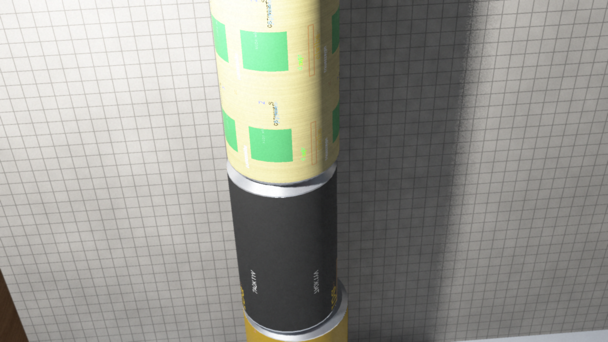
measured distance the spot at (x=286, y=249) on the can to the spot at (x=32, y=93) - 199 mm.
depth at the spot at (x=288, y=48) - 345 mm.
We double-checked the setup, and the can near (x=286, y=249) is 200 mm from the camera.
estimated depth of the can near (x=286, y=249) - 200 mm.
